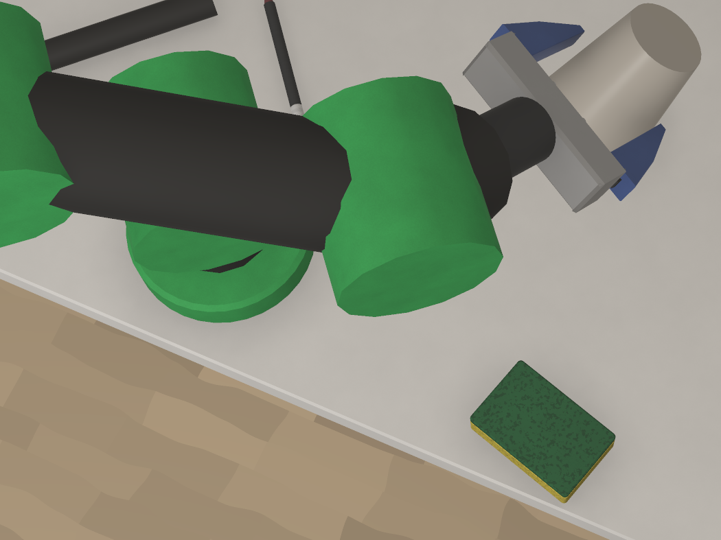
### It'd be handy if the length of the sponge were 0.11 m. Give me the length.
0.09 m

